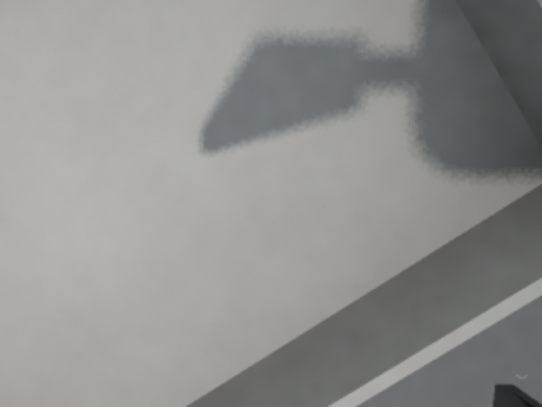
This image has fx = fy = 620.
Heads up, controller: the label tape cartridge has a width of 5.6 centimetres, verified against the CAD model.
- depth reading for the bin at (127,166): 24.6 centimetres
